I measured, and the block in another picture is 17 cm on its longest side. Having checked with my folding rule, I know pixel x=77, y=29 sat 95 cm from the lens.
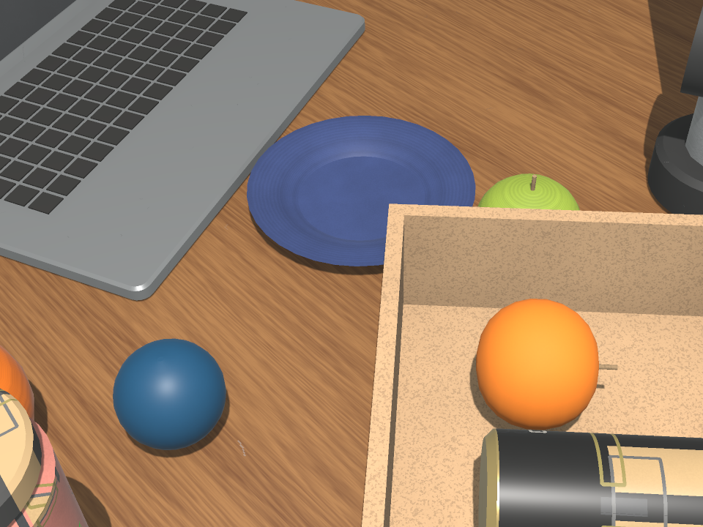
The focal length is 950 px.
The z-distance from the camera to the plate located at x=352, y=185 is 79 cm.
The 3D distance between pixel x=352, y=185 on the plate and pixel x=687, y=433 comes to 33 cm.
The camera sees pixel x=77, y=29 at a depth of 95 cm.
